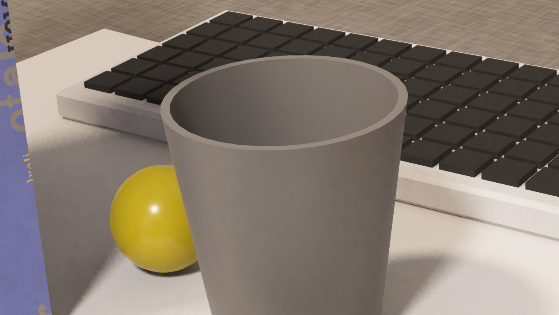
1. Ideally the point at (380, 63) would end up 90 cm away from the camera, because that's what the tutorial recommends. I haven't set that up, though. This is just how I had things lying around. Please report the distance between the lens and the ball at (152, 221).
roughly 53.1 cm
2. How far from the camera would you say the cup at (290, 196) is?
roughly 44.7 cm
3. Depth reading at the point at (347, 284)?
roughly 47.1 cm
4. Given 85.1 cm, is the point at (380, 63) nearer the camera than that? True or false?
true
